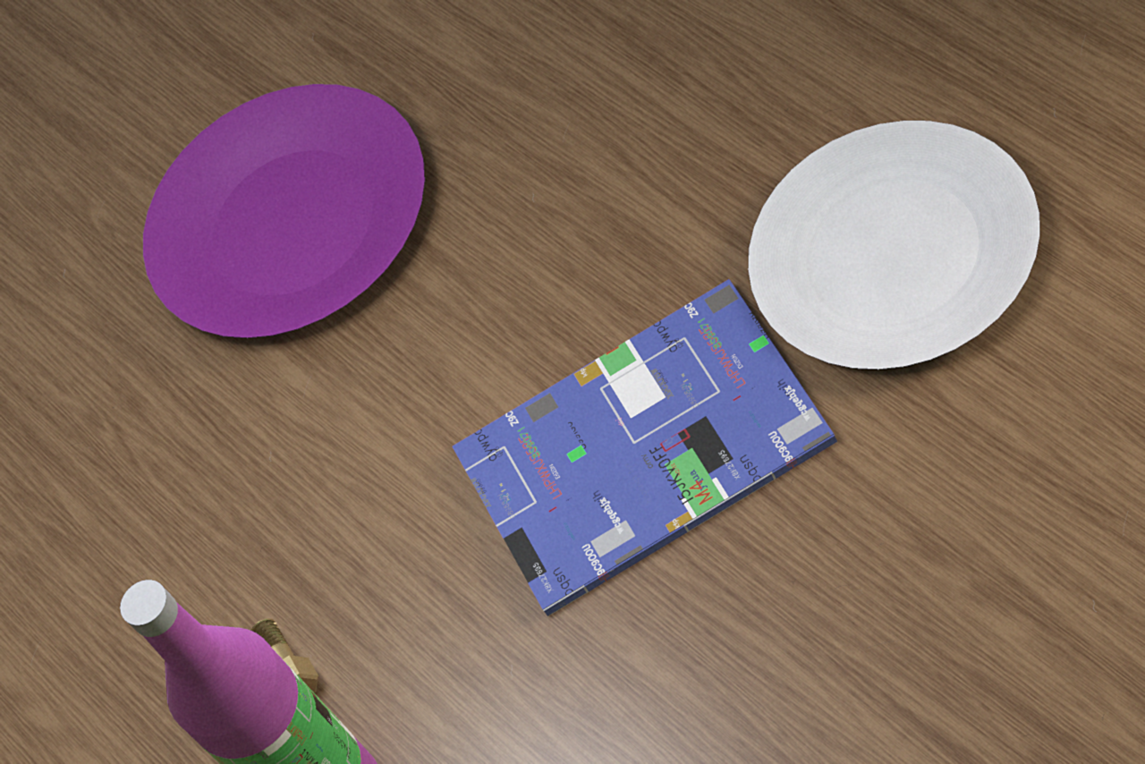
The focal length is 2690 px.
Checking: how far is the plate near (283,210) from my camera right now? about 2.15 m
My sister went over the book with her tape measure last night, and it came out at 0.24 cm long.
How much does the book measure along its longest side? Roughly 0.24 m. The 0.24 cm figure must have the wrong number or unit.
